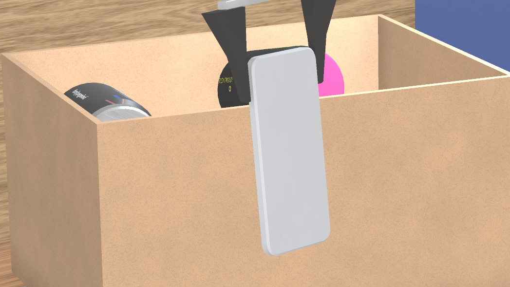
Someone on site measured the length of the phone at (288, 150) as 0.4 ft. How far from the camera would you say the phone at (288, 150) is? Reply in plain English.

Depth: 4.9 ft.

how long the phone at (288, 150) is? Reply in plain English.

It's 0.4 ft.

